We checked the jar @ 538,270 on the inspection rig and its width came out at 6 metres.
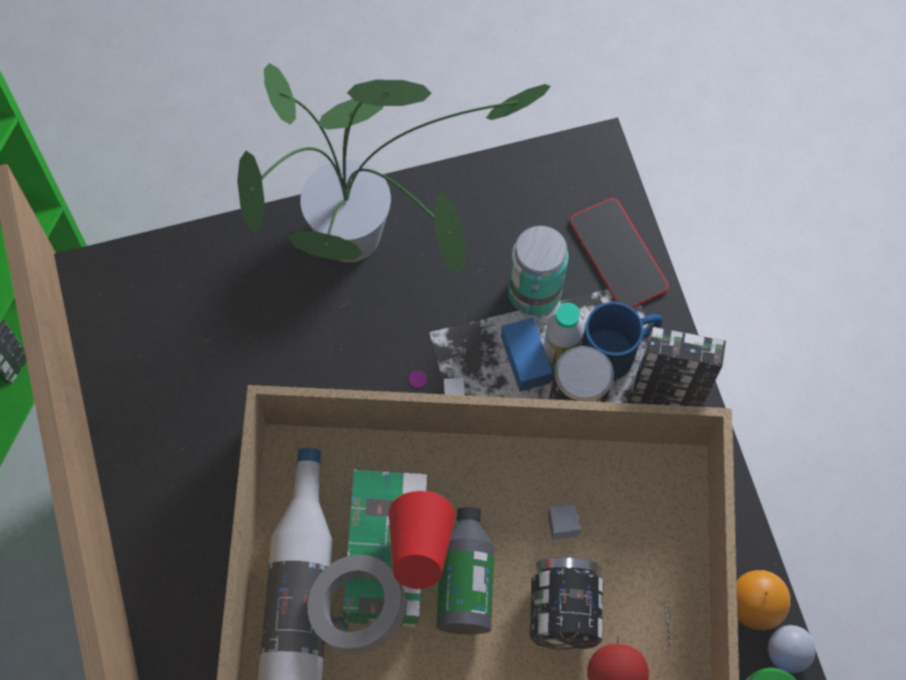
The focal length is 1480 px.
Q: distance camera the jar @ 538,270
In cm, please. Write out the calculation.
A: 6 metres can't be right, so I'll go by the picture.
Physical size ≈ 7.0 cm
Edge pixels: (510, 267), (565, 274)
Size in the image = √((565 − 510)² + (274 − 267)²) = 55 px
Distance from the camera = focal length × physical size / size in the image = 1480 × 7.0 / 55 = 188.4 cm
